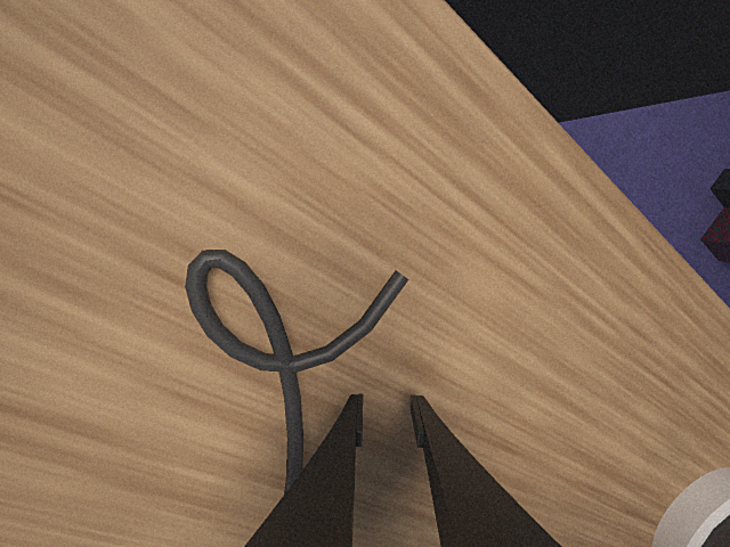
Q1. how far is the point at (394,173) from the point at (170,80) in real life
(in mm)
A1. Around 77mm.

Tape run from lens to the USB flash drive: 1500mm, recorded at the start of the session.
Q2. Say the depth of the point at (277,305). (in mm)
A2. Around 133mm.

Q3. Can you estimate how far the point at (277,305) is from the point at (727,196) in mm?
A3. Around 1697mm.

